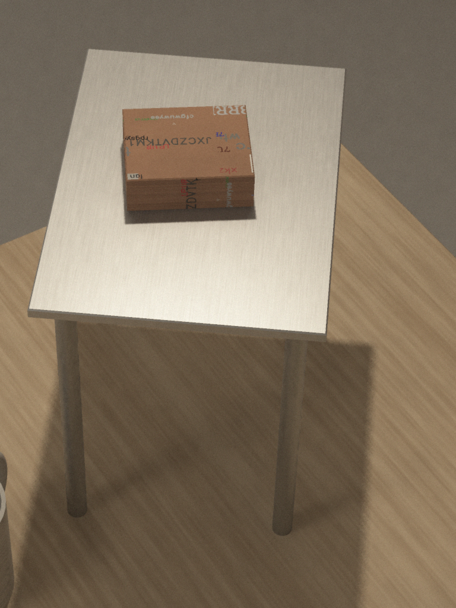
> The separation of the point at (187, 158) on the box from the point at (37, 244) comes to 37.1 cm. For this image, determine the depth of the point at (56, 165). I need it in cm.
284.2 cm from the camera.
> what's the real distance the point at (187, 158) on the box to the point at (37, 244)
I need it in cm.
37.1 cm, going by the figure you gave.
